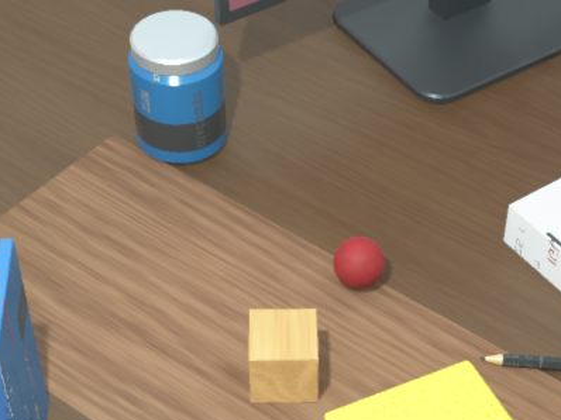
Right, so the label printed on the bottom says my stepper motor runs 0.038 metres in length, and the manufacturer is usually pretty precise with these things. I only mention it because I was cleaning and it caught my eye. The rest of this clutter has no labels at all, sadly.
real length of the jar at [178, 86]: 0.12 metres
